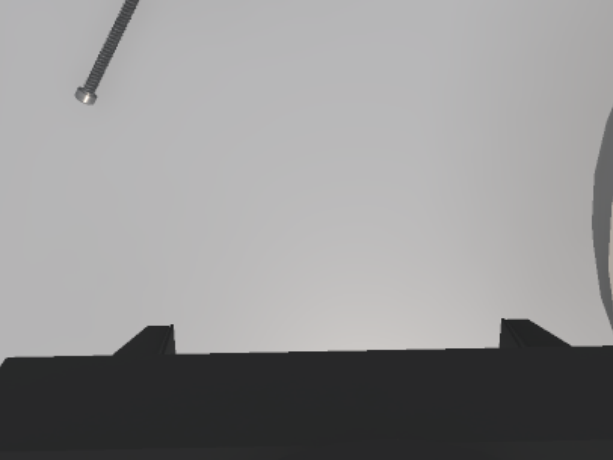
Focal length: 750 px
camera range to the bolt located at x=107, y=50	6.4 inches
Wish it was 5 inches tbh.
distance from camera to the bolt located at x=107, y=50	6.4 inches
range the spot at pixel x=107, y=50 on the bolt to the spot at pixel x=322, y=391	3.8 inches
